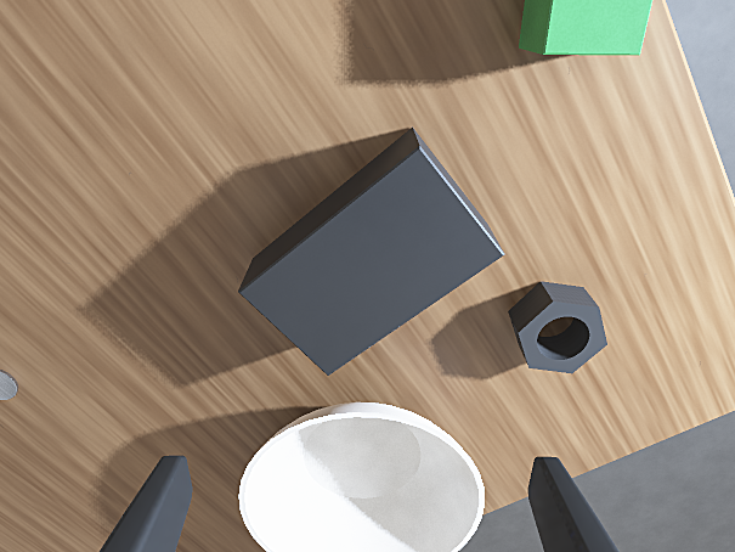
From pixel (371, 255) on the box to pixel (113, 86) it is 12.9 cm.
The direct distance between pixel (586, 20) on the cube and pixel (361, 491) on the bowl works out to 27.3 cm.
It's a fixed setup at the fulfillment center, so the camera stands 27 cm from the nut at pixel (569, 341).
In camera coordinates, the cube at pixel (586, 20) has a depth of 18 cm.
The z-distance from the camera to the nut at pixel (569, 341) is 27 cm.
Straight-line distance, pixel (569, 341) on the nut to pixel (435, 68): 15 cm.
